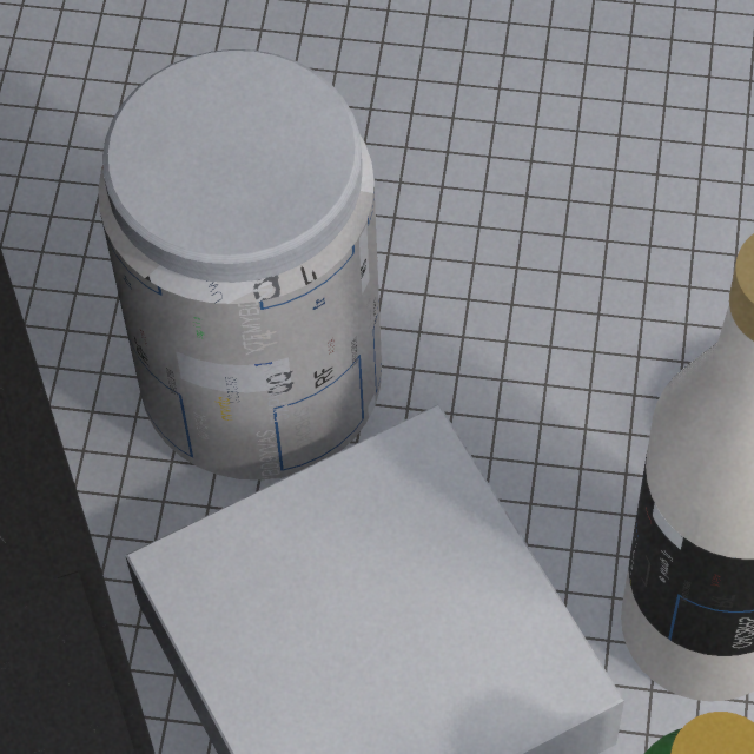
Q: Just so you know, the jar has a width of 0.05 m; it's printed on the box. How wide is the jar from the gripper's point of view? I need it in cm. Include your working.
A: True span = 5.0 cm (from the question)
No estimate is needed, so the answer is 5.0 cm.
